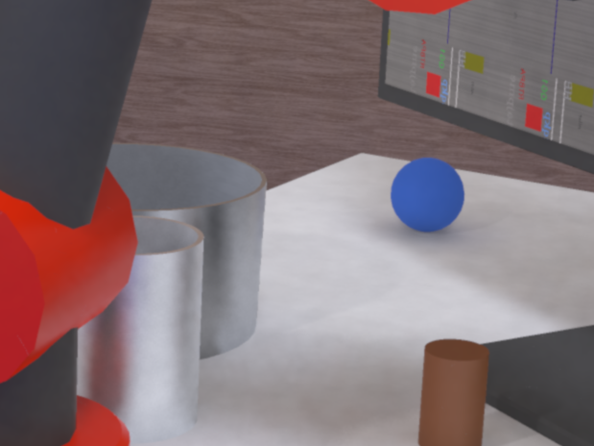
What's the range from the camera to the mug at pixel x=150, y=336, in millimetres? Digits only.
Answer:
891
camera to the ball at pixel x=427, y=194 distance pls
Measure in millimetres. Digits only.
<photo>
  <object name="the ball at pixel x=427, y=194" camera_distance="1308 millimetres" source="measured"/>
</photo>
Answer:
1308
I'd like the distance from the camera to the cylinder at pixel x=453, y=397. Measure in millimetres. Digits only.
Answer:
909
